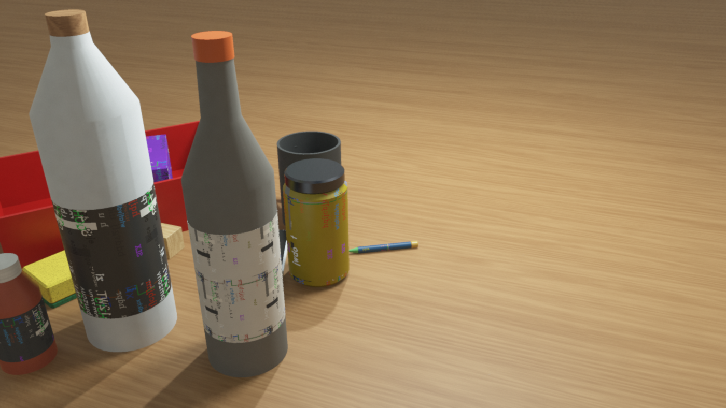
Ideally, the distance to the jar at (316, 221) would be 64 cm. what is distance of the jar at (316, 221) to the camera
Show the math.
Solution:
Actual size ≈ 14.2 cm
Edges: (313, 158), (320, 287)
Size in the image = √((320 - 313)² + (287 - 158)²) = 129 px
Focal length ≈ 630 px
Distance = focal length · actual size / size in the image = 630 · 14.2 / 129 = 69.3 cm
